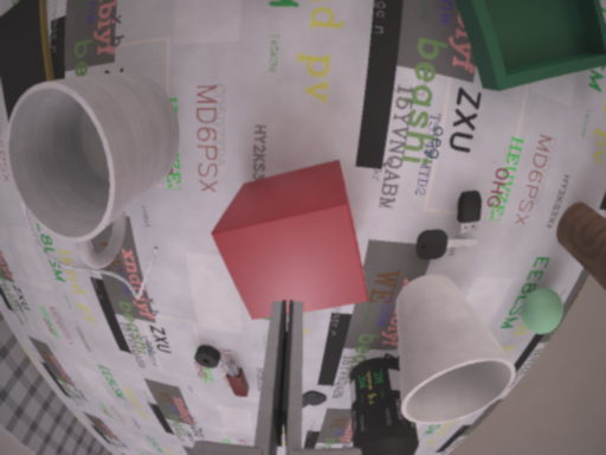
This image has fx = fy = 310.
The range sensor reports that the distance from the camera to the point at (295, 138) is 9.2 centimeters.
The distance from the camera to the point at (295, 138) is 9.2 centimeters.
